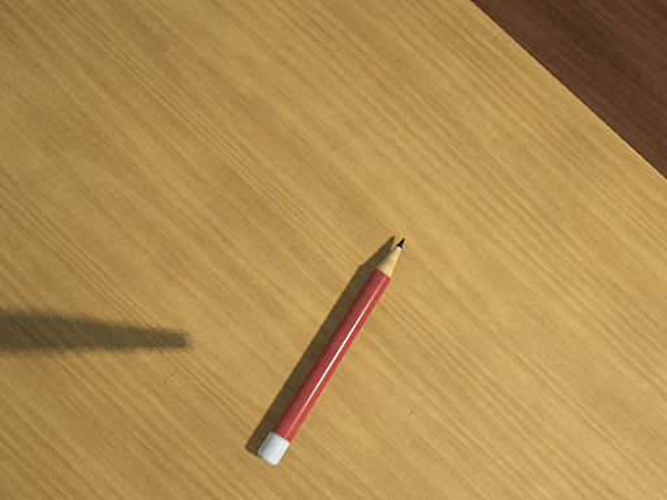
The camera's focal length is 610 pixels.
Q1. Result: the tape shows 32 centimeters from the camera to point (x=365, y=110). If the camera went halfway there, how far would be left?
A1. 16 centimeters

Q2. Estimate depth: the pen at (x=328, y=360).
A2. 28.4 centimeters

